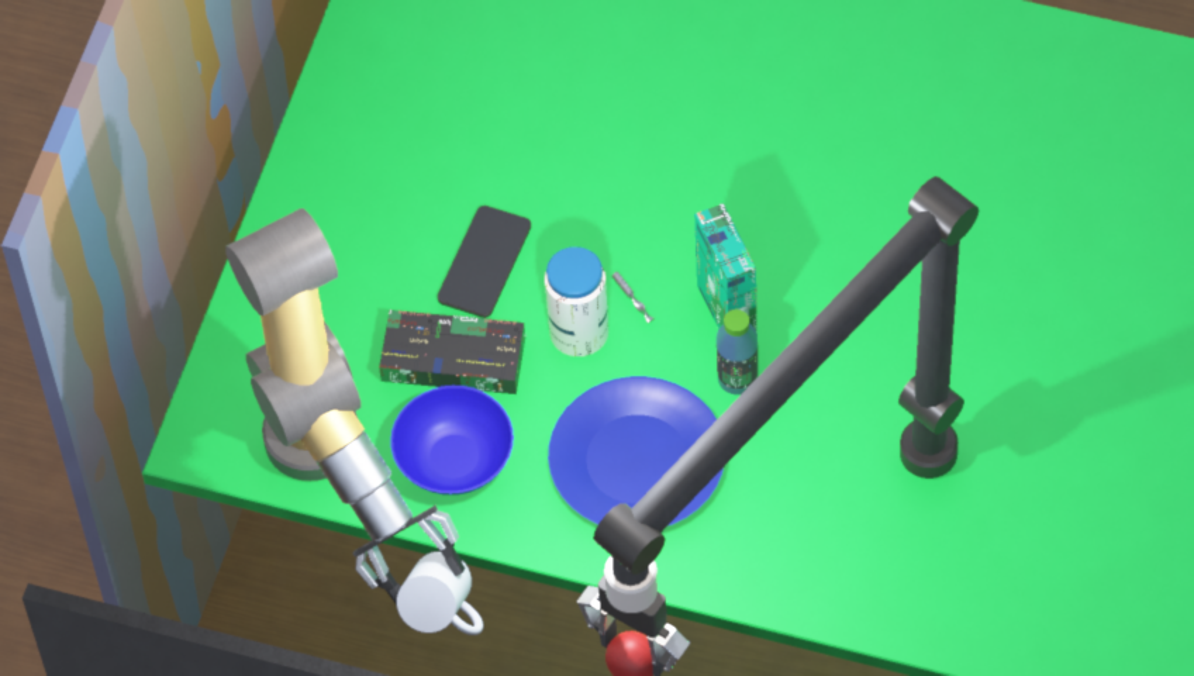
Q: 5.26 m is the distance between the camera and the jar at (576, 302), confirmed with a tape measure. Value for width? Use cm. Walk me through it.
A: Depth: about 526.0 cm, as given
Edge pixels: (546, 303), (605, 299)
Size in the image = sqrt((605 - 546)^2 + (303 - 299)^2) = 59 px
Focal length: about 4540 px
Actual size = depth * size in the image / focal length = 526.0 * 59 / 4540 = 6.8 cm
